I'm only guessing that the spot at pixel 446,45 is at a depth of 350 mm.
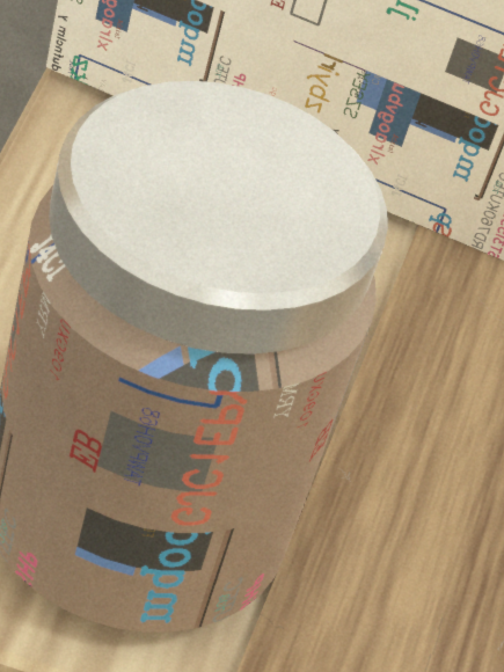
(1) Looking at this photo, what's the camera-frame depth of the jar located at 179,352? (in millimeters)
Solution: 351
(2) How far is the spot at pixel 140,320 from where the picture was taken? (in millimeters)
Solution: 347
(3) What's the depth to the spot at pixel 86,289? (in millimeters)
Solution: 352
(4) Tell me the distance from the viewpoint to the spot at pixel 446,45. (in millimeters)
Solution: 484
